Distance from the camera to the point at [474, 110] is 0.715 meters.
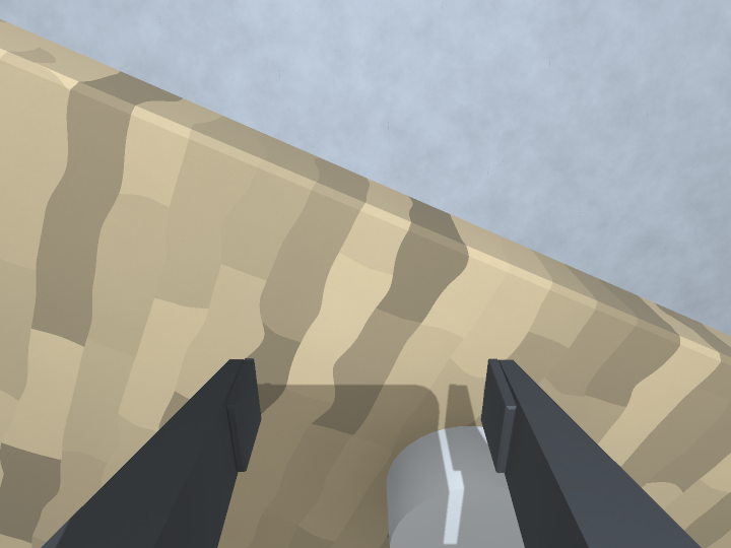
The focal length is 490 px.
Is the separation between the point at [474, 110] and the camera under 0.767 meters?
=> yes
